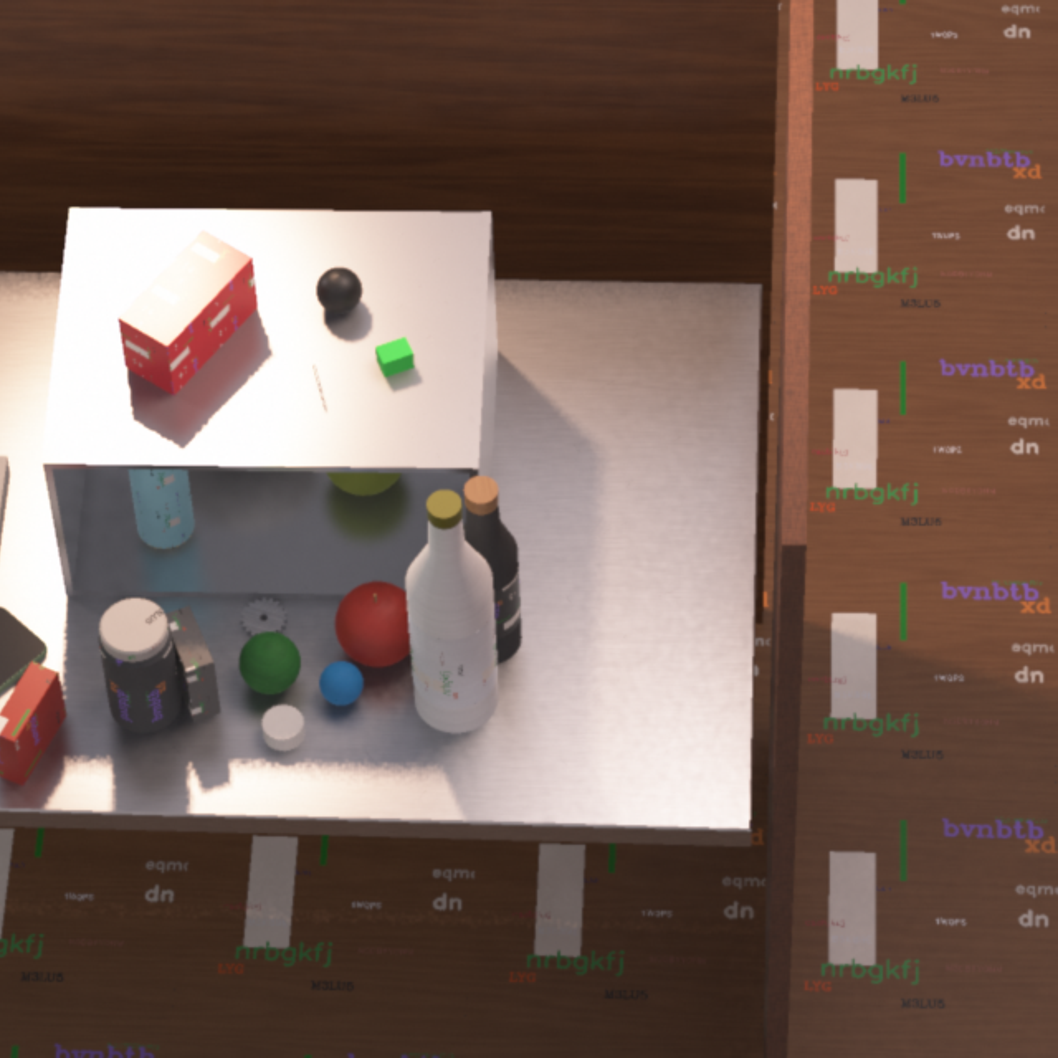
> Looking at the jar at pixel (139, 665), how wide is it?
I'd put it at 6 cm.
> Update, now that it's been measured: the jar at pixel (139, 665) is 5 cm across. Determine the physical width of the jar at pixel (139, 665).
5 cm wide.
